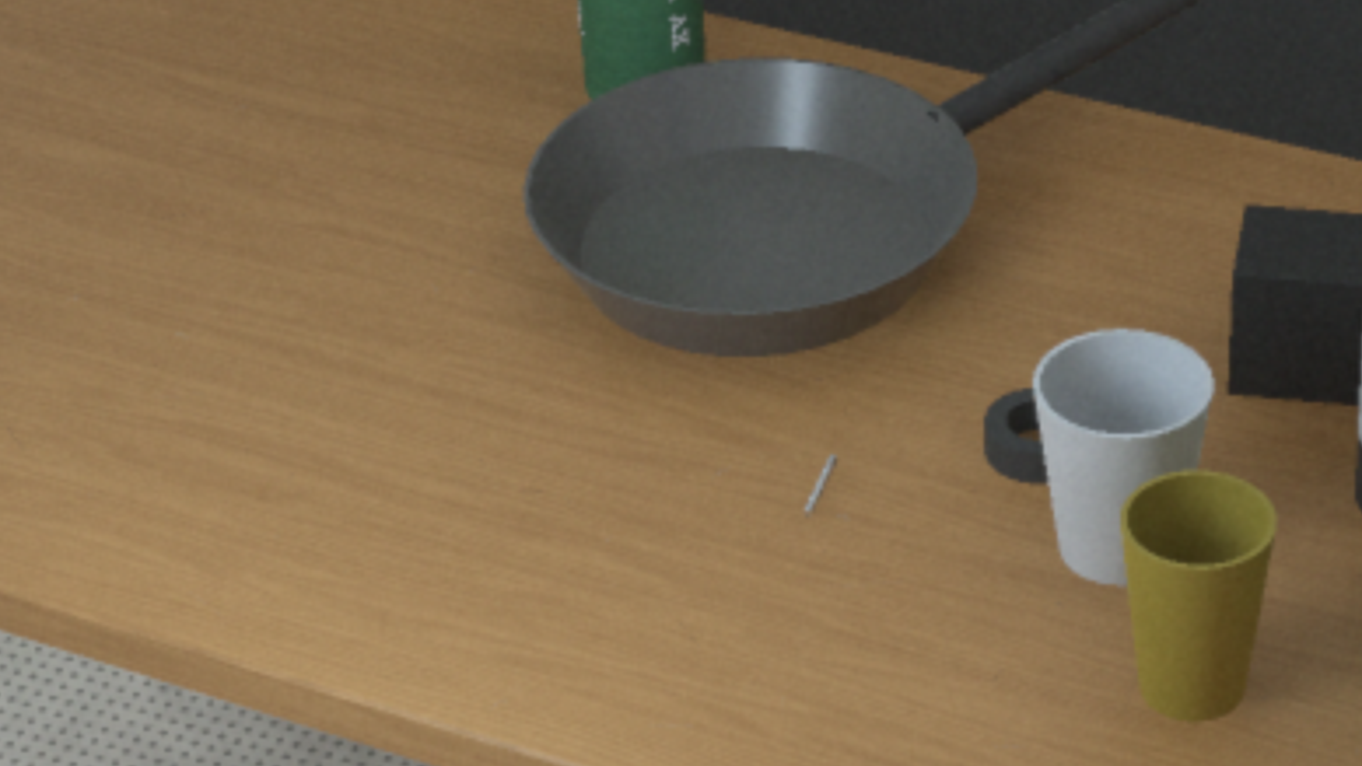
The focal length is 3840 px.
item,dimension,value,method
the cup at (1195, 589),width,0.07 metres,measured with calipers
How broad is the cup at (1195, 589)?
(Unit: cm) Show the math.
Real size ≈ 7.0 cm (as stated)
Answer: 7.0 cm
